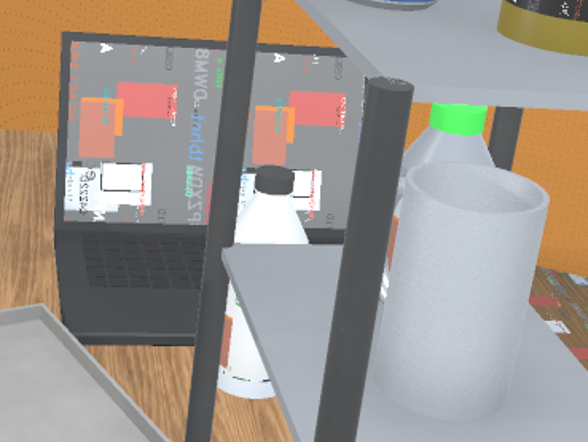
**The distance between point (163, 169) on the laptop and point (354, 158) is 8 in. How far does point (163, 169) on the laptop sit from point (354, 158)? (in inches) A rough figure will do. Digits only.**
8

